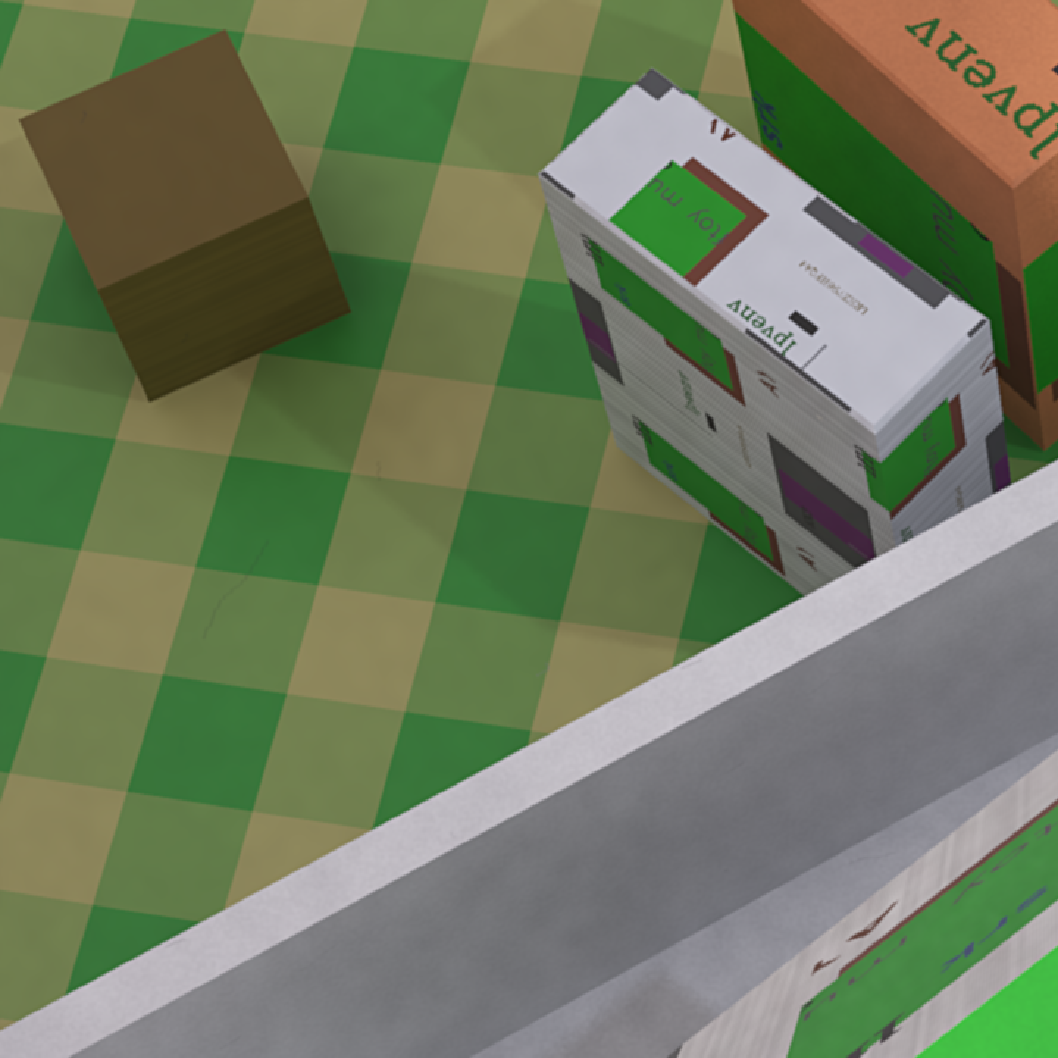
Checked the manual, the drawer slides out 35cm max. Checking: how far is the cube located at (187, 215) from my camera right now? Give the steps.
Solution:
Actual span ~ 3.9 cm
Opposite edges: (84, 262), (292, 166)
Span in pixels = sqrt((292 - 84)**2 + (262 - 166)**2) = 229 px
Focal length ~ 4650 px
Distance from the camera = focal length * actual span / span in pixels = 4650 * 3.9 / 229 = 79.2 cm
